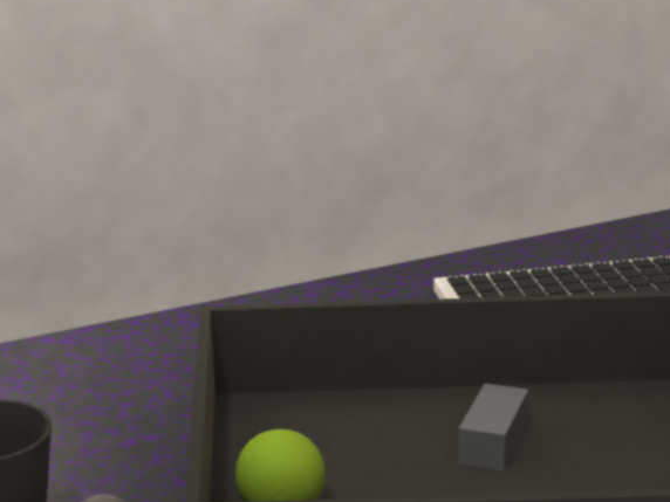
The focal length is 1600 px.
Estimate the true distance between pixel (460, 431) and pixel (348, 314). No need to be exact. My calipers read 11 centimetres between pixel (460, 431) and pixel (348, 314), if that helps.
11 centimetres
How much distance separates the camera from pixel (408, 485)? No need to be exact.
around 83 centimetres
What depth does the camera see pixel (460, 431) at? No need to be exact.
around 85 centimetres
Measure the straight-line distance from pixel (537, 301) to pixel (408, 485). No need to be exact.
around 15 centimetres
